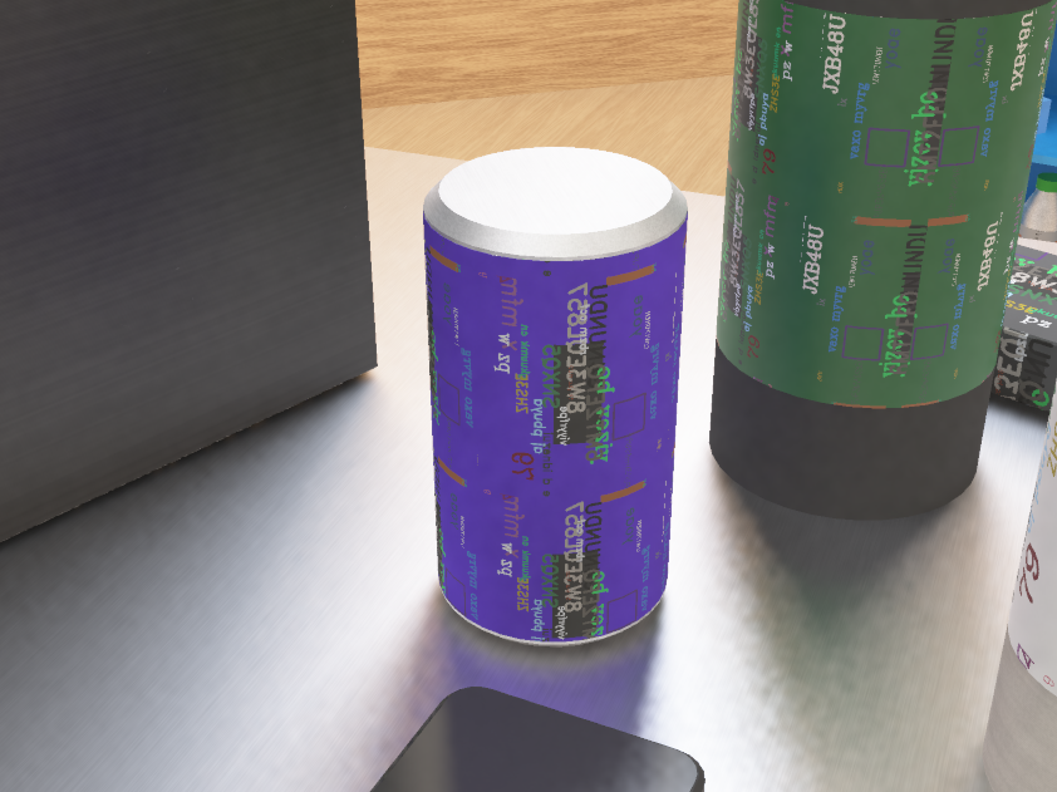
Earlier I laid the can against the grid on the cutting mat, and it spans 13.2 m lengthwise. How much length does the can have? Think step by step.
13.2 m can't be right, so I'll go by the picture.
Distance ≈ 39.0 cm
Endpoints: (555, 147), (555, 645)
Size in pixels = 645 - 147 = 498 px
Focal length ≈ 1470 px
Physical size = distance × size in pixels / focal length = 39.0 × 498 / 1470 = 13.2 cm
